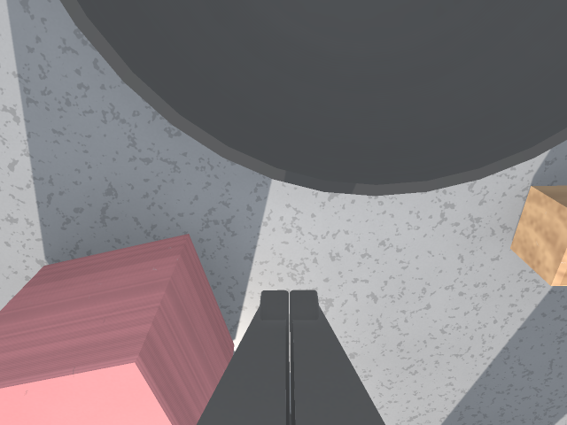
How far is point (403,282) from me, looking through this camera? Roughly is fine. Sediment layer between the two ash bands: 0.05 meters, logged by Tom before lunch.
0.15 meters.
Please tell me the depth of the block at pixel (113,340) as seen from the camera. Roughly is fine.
0.09 meters.
